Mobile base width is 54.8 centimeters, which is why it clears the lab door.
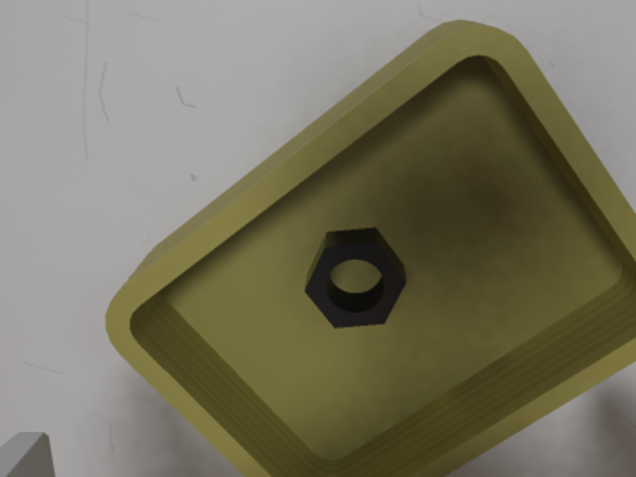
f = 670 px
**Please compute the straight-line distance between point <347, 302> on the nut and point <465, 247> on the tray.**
about 3 centimeters

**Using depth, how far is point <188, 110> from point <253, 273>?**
about 3.9 centimeters

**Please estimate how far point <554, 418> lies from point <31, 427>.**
about 13.5 centimeters

